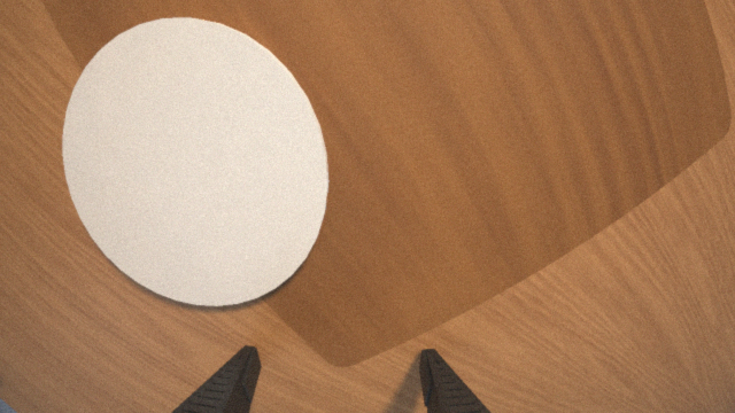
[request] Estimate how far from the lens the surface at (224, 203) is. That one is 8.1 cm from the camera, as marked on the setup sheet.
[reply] 8.1 cm
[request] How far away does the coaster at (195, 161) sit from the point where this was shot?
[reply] approximately 7.7 cm
